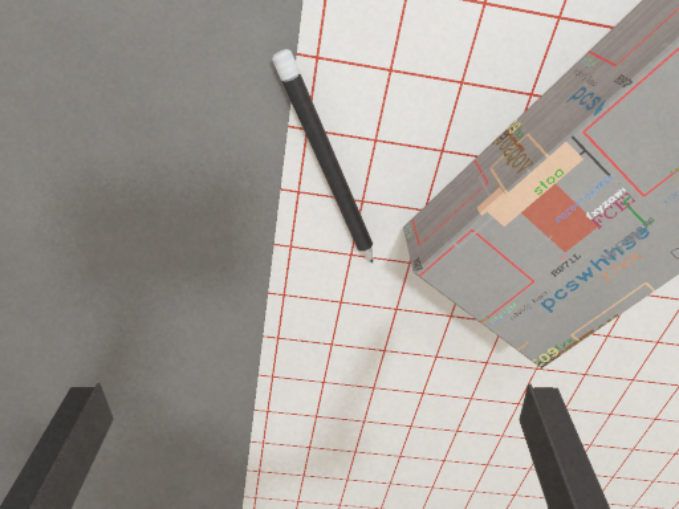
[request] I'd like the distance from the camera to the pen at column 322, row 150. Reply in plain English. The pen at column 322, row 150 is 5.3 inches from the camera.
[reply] Along the camera's viewing axis, the pen at column 322, row 150 is 5.3 inches out.
